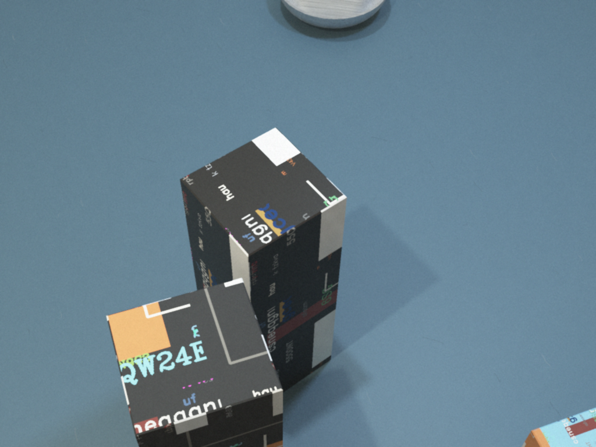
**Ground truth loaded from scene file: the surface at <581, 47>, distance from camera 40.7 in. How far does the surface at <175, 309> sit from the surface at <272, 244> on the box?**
3.1 in

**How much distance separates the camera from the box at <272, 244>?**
21.7 in

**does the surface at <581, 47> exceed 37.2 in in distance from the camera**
yes

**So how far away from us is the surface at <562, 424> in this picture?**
24 in

